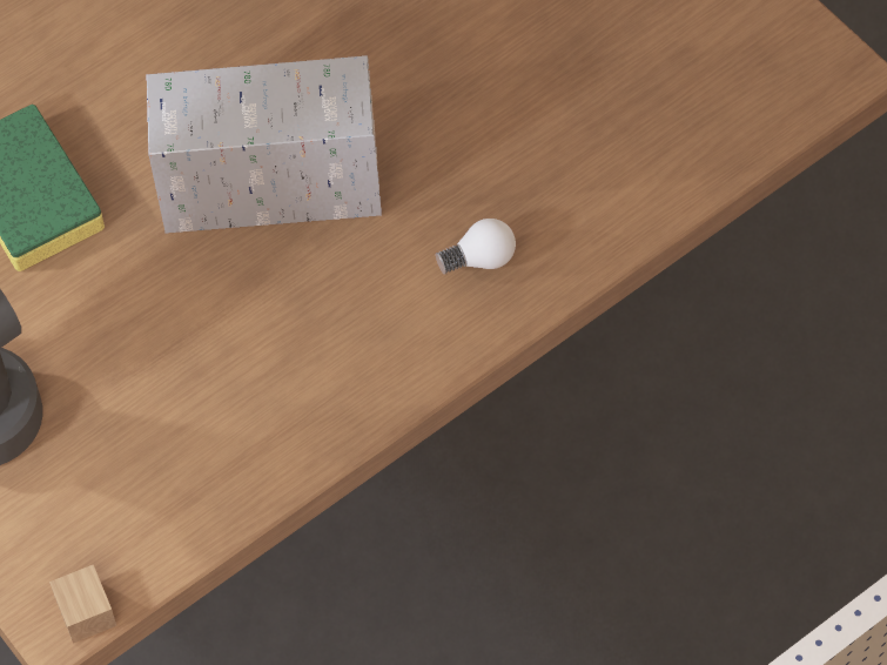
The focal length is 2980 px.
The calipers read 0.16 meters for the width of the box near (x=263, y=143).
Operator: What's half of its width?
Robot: 0.08 meters.
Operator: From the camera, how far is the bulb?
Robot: ~2.13 meters.
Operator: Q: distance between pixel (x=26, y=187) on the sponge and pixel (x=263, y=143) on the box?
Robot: ~0.2 meters.
